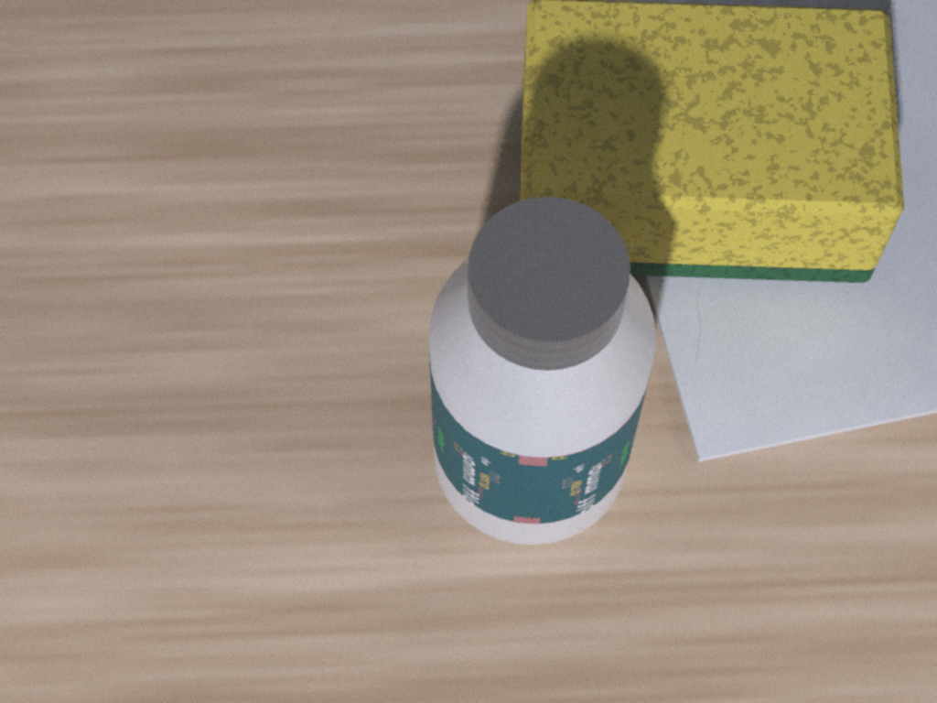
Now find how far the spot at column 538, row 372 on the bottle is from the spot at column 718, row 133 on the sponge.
Estimated: 99mm.

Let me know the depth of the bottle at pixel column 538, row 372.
Its depth is about 326mm.

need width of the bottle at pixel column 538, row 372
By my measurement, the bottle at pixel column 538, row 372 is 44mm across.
It's 44mm, as stated.

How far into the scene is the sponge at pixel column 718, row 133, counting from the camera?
401mm from the camera.

